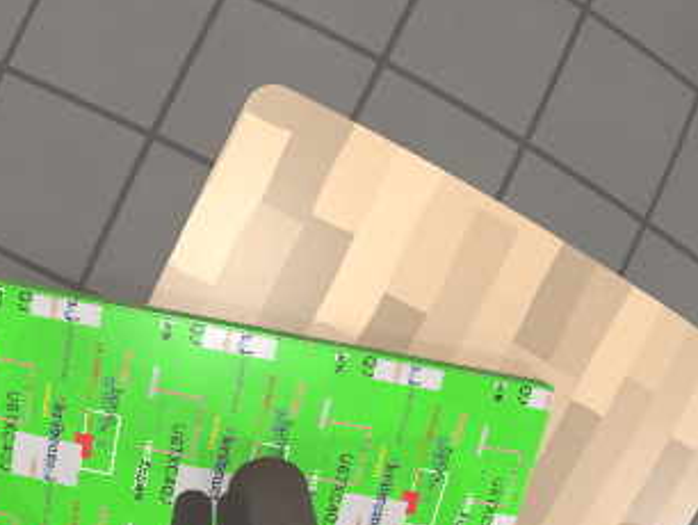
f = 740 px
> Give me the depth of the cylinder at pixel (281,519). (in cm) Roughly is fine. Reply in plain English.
The range from the camera to the cylinder at pixel (281,519) is 19 centimetres.
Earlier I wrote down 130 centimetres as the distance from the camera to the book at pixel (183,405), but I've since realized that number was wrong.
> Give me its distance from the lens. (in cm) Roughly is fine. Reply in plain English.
The distance from the camera to the book at pixel (183,405) is 23 centimetres.
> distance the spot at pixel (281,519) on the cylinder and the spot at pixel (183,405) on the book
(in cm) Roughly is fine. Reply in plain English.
A straight line from the spot at pixel (281,519) on the cylinder to the spot at pixel (183,405) on the book would be 6 centimetres long.
